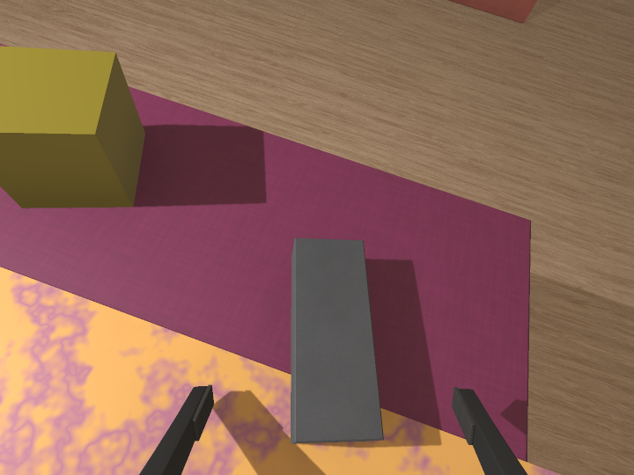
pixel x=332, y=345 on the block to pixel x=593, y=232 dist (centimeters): 119.6
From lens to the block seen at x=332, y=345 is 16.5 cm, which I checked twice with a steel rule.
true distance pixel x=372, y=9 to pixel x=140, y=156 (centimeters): 156.6
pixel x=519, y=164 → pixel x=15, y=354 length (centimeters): 129.1
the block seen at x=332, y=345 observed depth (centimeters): 16.5
